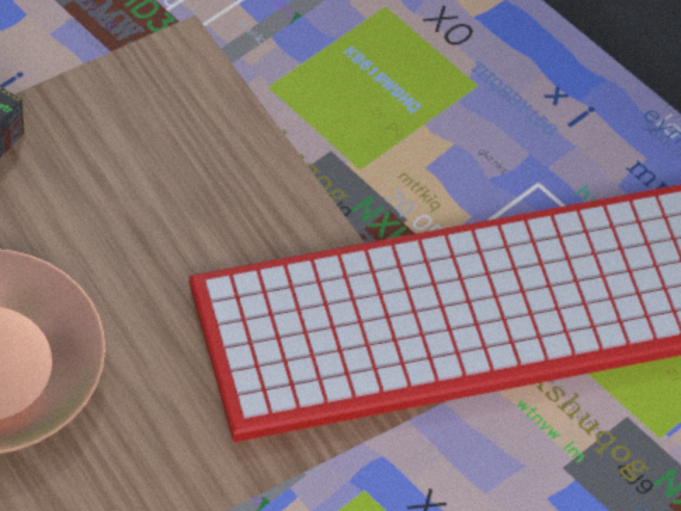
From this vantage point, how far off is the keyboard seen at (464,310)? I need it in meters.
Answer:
1.97 metres
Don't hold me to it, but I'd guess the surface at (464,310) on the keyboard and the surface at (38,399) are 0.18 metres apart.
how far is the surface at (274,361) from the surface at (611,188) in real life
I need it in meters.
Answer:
0.29 metres
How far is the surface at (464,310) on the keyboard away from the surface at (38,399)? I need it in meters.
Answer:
0.29 metres
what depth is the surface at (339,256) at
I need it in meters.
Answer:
1.99 metres
